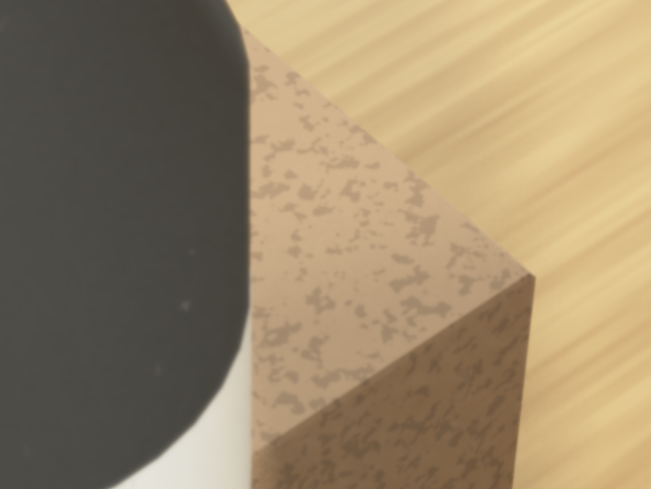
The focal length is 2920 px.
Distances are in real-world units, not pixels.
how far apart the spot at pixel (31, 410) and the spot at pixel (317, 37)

approx. 292 millimeters

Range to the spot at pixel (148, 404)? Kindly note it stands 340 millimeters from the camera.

340 millimeters

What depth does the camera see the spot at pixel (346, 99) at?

approx. 600 millimeters

